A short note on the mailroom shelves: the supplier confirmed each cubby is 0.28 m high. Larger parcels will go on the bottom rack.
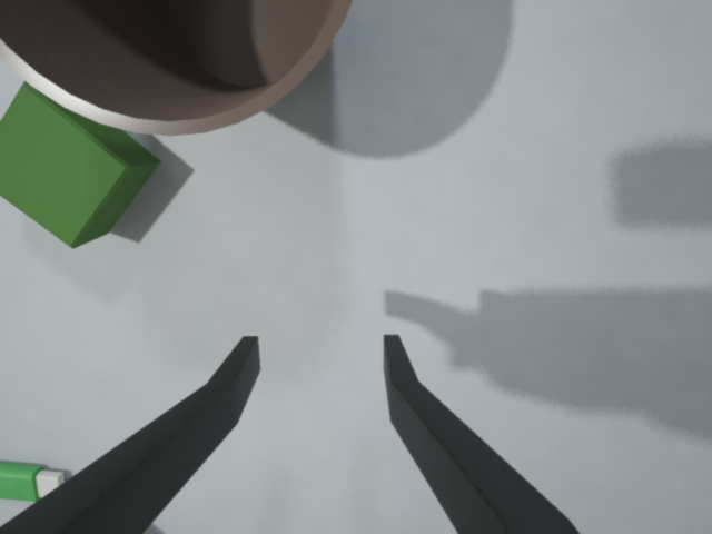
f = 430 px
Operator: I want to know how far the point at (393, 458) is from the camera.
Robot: I'd estimate 0.223 m.
